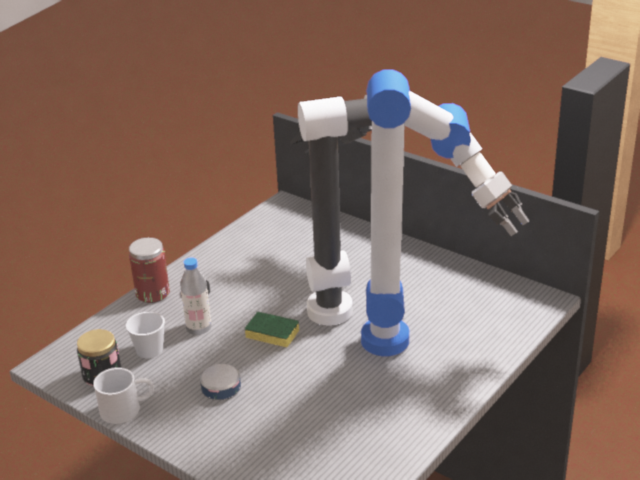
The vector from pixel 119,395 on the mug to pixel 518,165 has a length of 2.89 m.
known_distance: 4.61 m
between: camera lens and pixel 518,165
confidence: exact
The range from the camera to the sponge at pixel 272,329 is 2.34 m.
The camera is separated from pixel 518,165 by 4.61 m.
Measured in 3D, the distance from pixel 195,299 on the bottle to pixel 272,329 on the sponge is 0.19 m.
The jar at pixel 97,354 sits 2.19 m from the camera.
